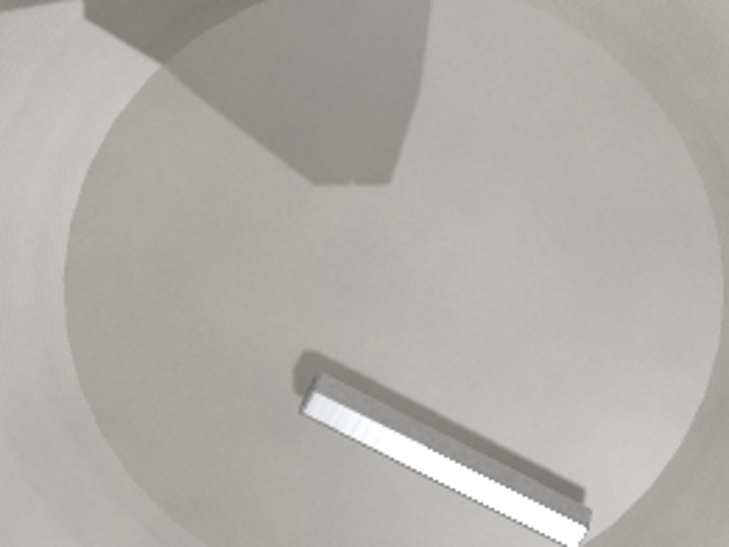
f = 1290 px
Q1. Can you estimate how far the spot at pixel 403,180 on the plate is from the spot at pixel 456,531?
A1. It's about 72 mm.

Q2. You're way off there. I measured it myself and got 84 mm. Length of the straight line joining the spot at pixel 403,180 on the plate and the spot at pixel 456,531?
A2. From what you told me, 84 mm.

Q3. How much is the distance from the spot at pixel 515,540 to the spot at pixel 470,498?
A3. Straight line: 20 mm.

